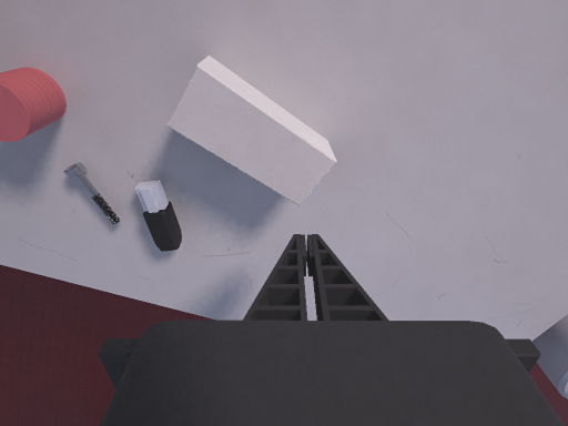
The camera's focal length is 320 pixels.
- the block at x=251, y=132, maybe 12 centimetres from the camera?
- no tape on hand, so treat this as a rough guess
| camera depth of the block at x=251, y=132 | 13 centimetres |
